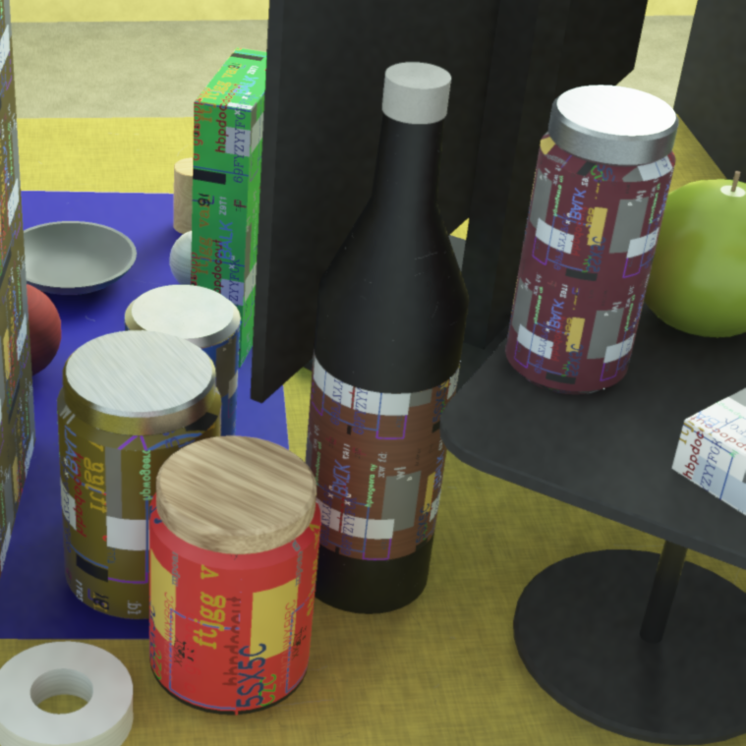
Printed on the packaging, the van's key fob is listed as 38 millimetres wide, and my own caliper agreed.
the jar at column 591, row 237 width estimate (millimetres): 59
